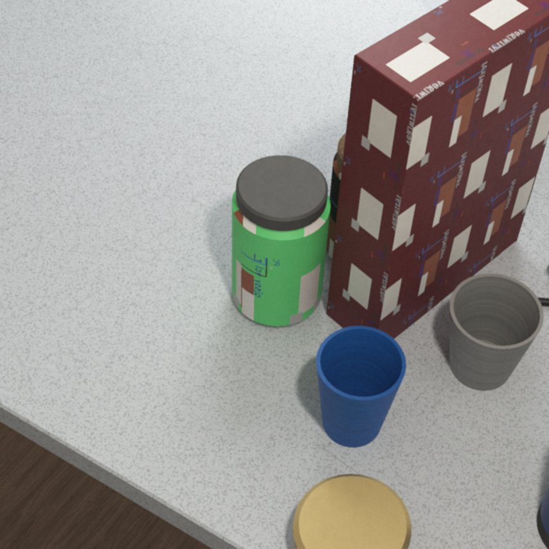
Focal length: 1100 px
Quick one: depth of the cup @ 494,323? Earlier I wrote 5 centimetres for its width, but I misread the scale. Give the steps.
Physical size ≈ 7.1 cm
Endpoints: (450, 331), (538, 332)
Size in pixels = √((538 − 450)² + (332 − 331)²) = 88 px
Depth = focal length × physical size / size in pixels = 1100 × 7.1 / 88 = 88.8 cm
